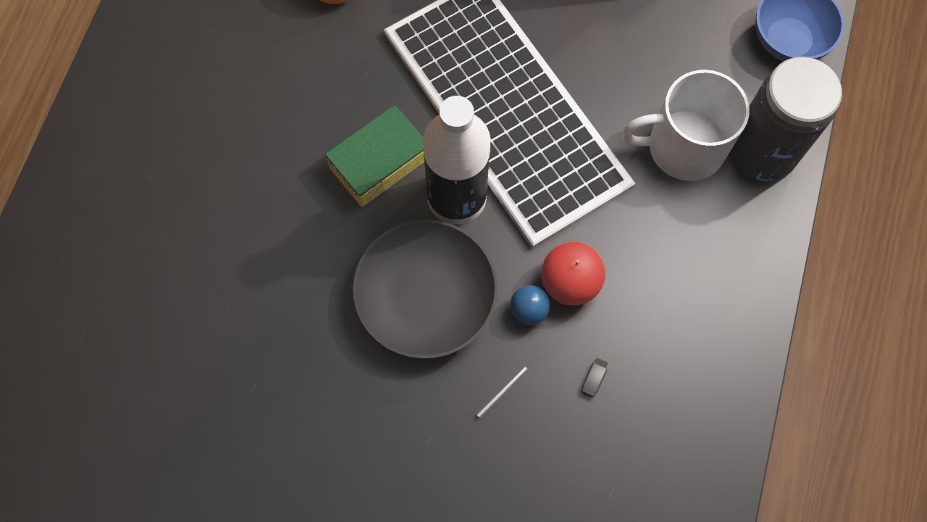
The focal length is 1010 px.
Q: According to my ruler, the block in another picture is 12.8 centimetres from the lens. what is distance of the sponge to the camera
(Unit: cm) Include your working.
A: True size ≈ 6.7 cm
Edges: (359, 129), (396, 181)
Size in pixels = √((396 − 359)² + (181 − 129)²) = 64 px
Depth = focal length × true size ÷ size in pixels = 1010 × 6.7 ÷ 64 = 105.7 cm
